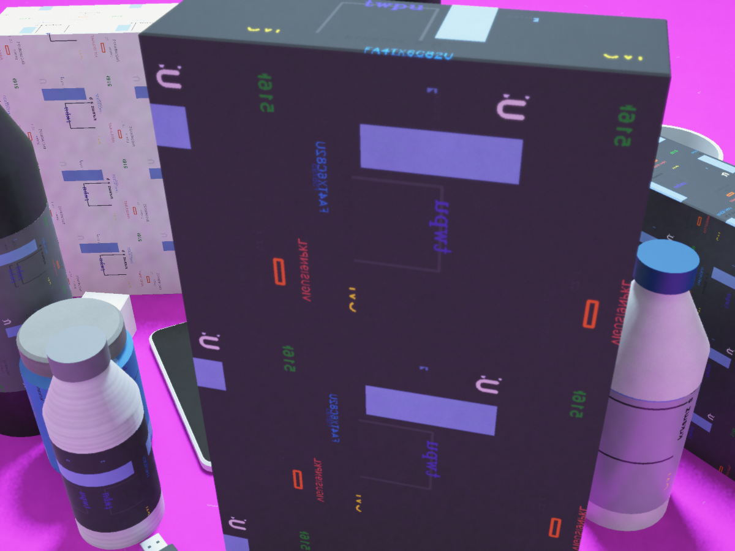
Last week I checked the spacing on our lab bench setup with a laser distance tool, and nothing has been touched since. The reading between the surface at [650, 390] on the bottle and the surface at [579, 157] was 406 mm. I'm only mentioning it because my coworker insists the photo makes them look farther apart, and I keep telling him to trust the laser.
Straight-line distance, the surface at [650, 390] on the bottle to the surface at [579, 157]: 406 mm.
